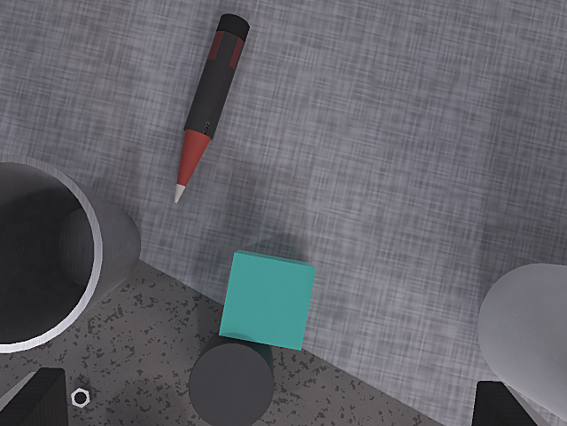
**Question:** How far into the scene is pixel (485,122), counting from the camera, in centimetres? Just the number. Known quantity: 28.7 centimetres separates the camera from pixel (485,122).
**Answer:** 28.7

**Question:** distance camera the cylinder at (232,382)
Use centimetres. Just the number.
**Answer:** 23.1

